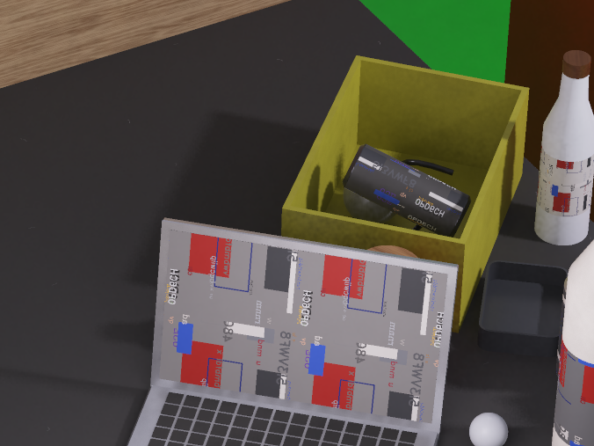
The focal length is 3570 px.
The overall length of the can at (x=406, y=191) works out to 0.13 metres.
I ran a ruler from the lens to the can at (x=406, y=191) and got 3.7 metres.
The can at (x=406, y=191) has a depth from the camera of 3.7 metres.
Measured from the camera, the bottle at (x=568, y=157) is 3.75 metres away.
